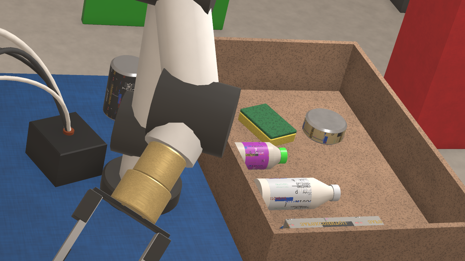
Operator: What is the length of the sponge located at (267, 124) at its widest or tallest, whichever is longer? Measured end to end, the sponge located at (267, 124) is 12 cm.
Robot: 12 cm
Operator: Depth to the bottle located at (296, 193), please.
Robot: approximately 206 cm
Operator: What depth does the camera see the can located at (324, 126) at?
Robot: approximately 231 cm
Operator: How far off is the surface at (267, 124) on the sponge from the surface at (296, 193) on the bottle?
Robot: approximately 27 cm
